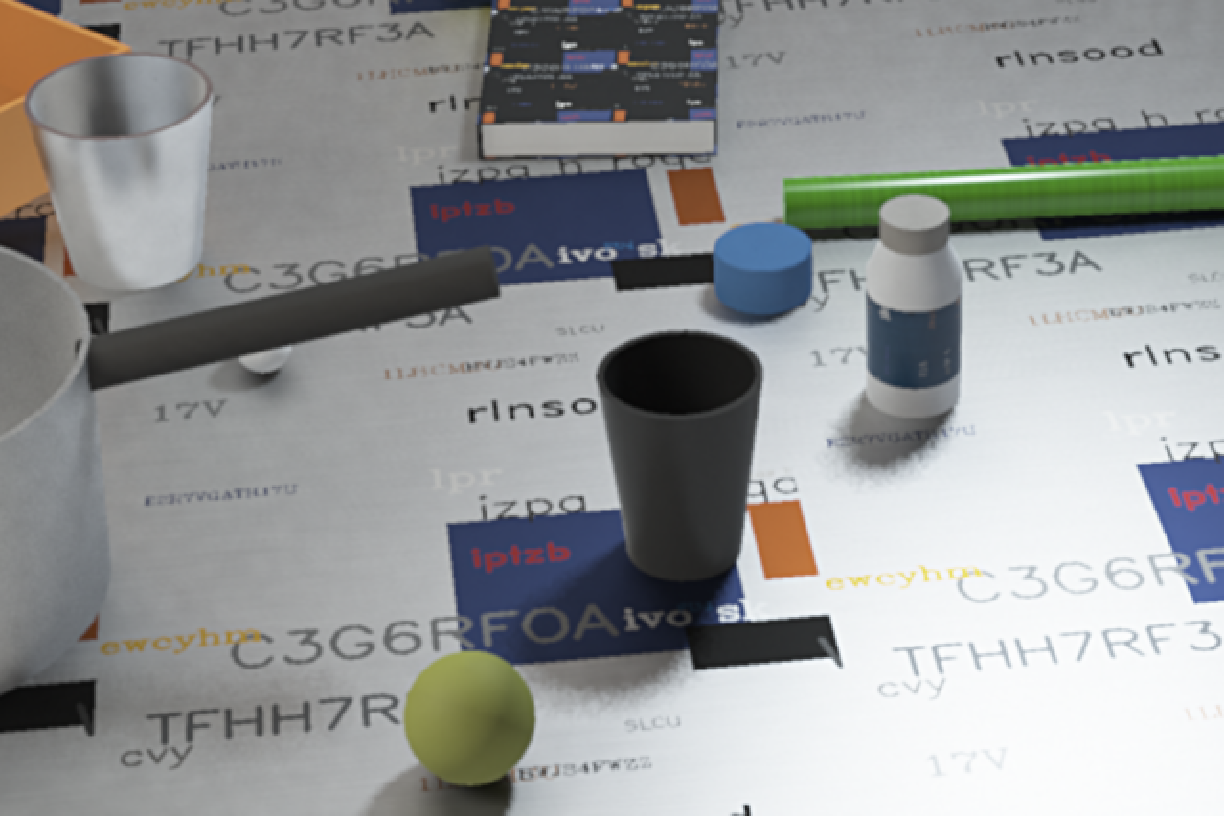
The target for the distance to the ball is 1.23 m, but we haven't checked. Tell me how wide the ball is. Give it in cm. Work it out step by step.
Distance ≈ 135.9 cm
Edges: (422, 670), (516, 764)
Size in pixels = sqrt((516 - 422)^2 + (764 - 670)^2) = 133 px
Focal length ≈ 3600 px
Physical size = distance * size in pixels / focal length = 135.9 * 133 / 3600 = 5.0 cm
